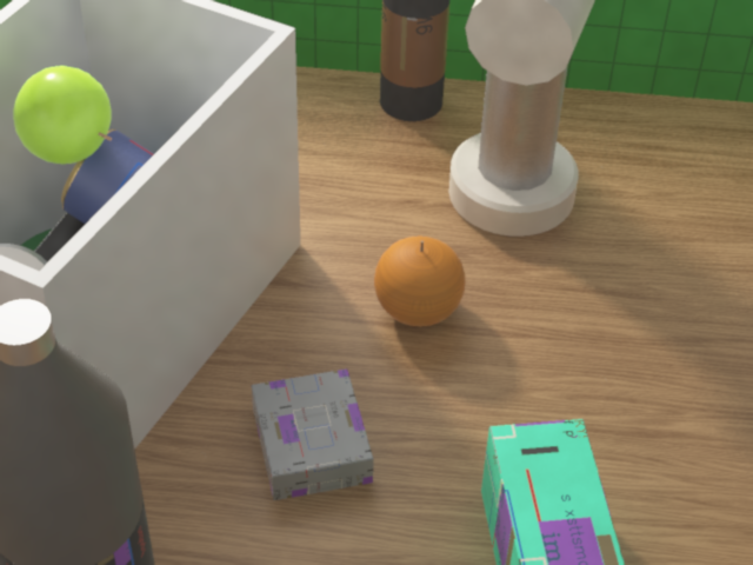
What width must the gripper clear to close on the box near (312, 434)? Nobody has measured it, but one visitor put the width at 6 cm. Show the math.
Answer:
Distance ≈ 97.7 cm
Endpoints: (261, 443), (362, 424)
Apparent size = √((362 − 261)² + (443 − 424)²) = 103 px
Focal length ≈ 1360 px
Real size = distance × apparent size / focal length = 97.7 × 103 / 1360 = 7.4 cm
